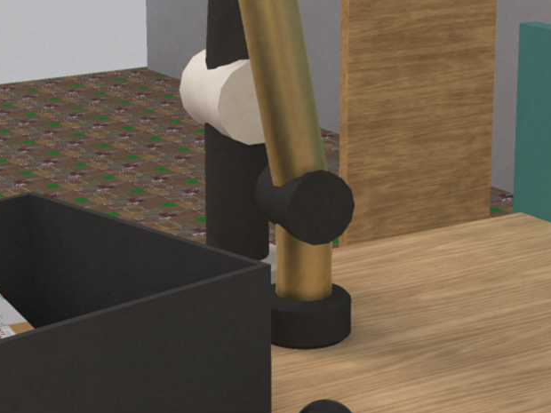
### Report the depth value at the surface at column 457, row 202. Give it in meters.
about 3.951 metres

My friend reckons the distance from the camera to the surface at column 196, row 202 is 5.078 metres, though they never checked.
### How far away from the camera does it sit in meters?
about 4.698 metres

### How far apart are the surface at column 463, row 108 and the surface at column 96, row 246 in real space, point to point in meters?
about 2.67 metres

